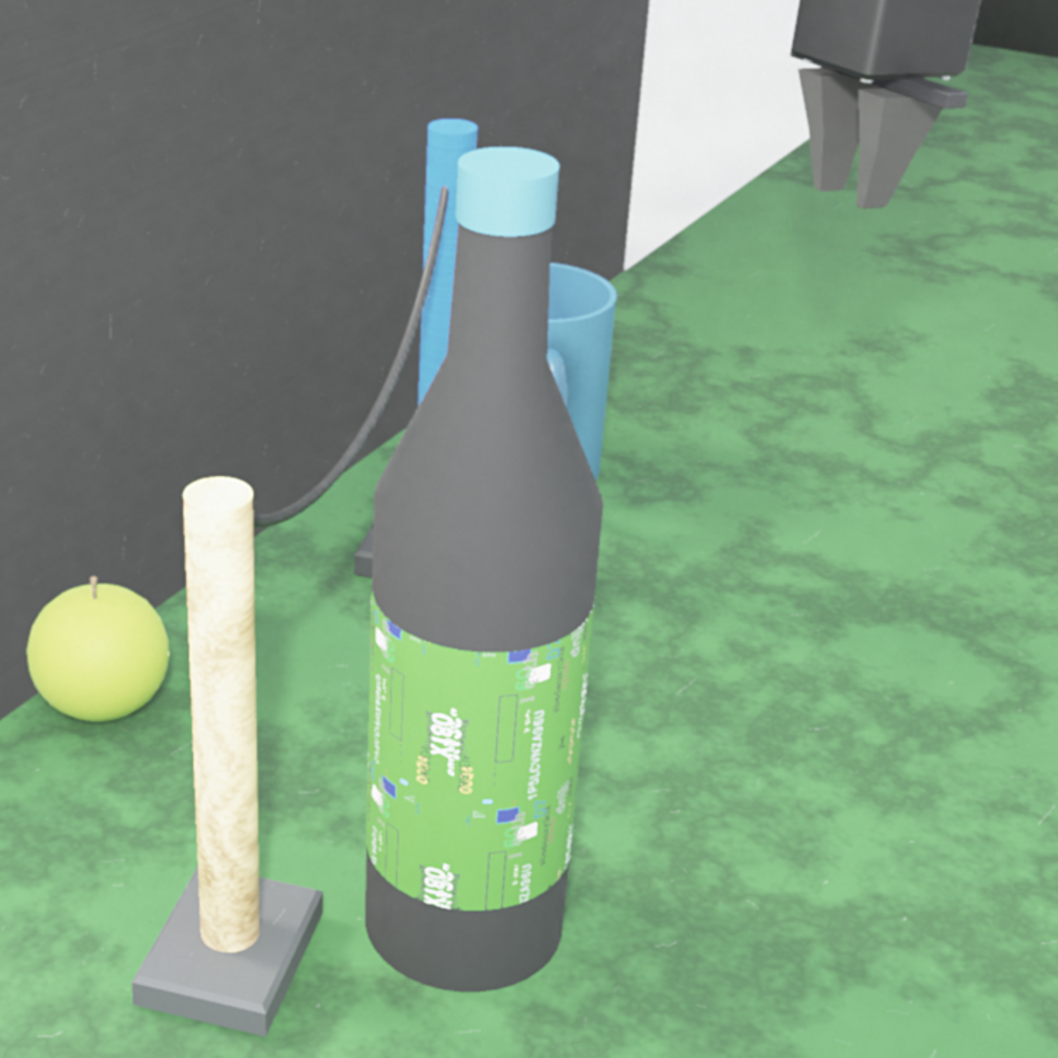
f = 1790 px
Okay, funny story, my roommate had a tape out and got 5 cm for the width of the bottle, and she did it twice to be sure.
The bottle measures 5 cm across.
